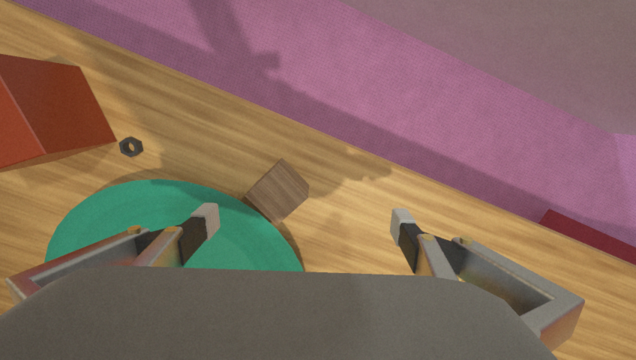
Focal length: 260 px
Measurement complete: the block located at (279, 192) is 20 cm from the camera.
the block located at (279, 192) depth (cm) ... 20
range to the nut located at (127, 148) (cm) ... 22.2
